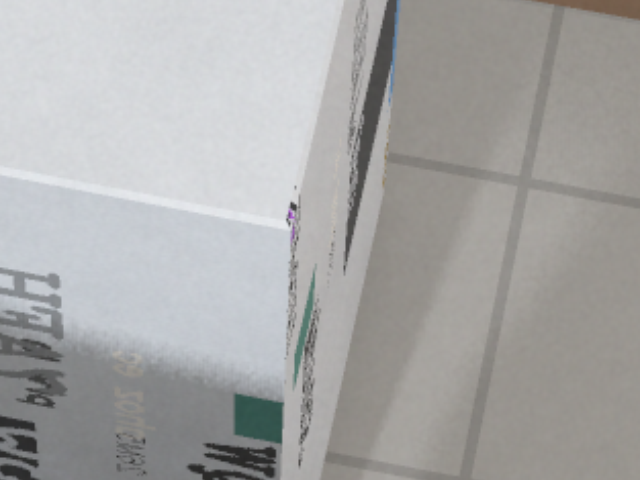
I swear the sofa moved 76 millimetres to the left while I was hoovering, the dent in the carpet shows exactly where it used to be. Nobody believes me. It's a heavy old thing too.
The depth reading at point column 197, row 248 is 552 millimetres.
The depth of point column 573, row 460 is 716 millimetres.
